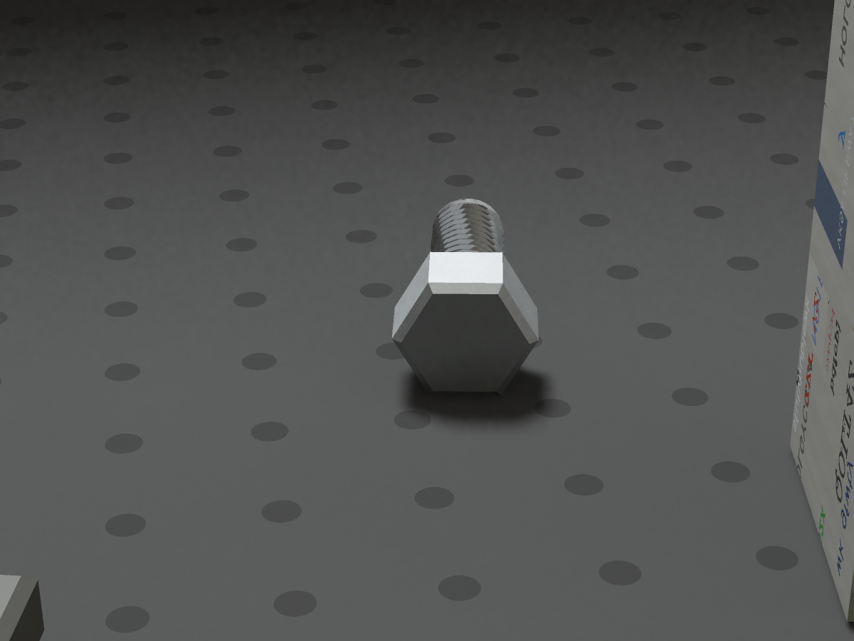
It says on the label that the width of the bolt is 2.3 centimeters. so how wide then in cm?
2.3 centimeters
